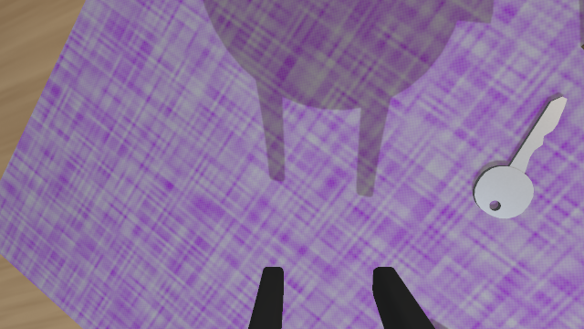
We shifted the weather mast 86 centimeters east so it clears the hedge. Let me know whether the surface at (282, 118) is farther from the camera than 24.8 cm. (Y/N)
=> N
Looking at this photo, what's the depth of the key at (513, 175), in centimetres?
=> about 13.4 cm
